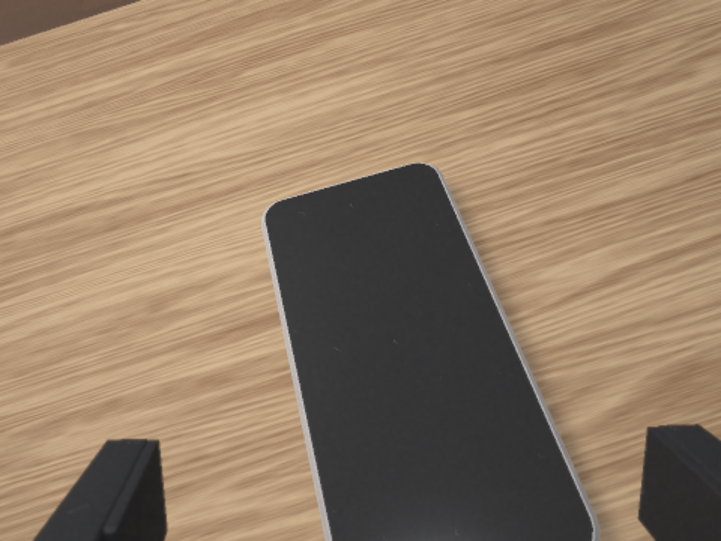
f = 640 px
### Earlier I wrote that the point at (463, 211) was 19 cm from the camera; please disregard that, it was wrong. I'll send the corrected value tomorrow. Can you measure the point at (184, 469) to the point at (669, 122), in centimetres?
21.3

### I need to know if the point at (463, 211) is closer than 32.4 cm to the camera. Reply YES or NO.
YES

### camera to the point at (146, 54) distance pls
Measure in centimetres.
31.7

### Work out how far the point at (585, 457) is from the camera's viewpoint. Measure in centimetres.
18.5

